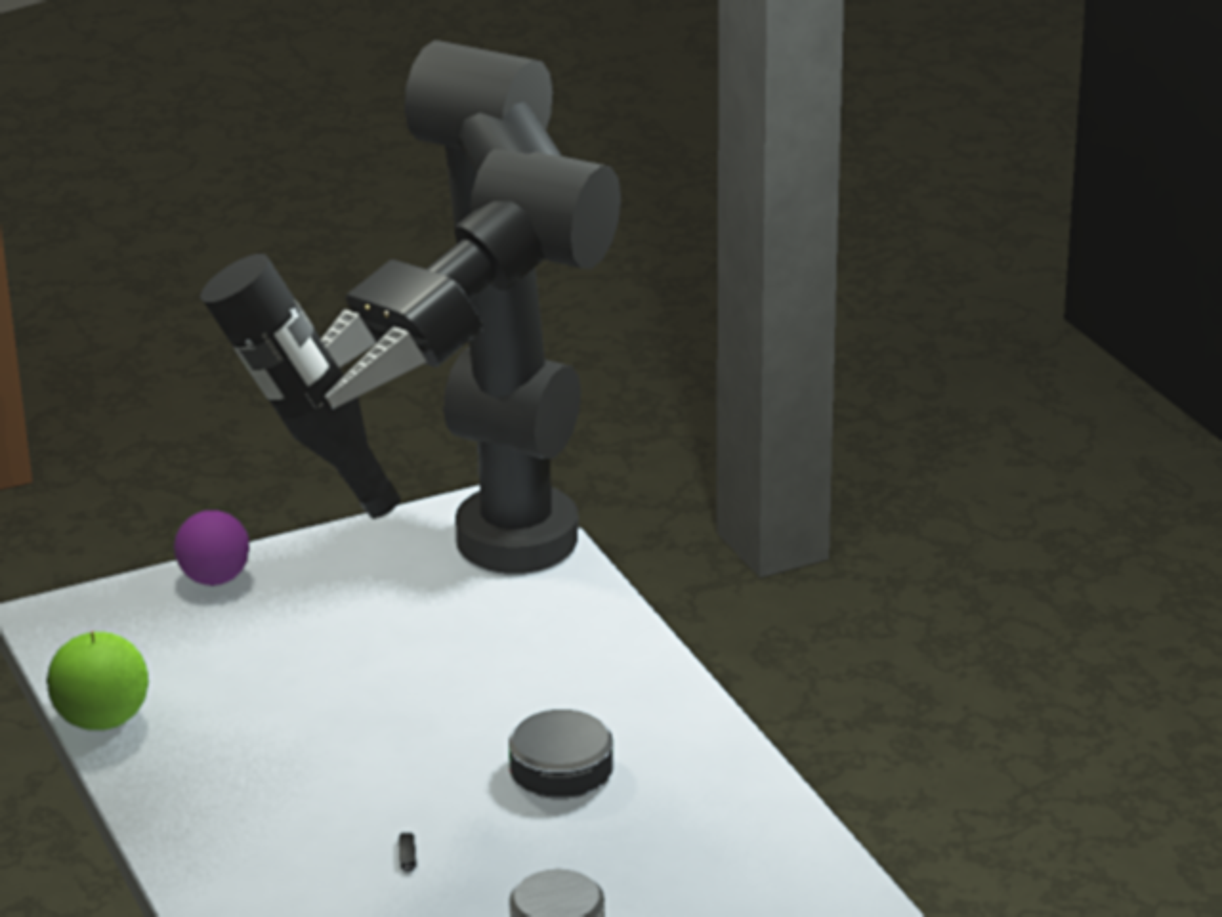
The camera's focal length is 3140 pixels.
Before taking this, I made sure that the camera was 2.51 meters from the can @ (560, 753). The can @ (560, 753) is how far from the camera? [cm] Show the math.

Depth = 251.0 cm (from the question)
So the depth is 251.0 cm.
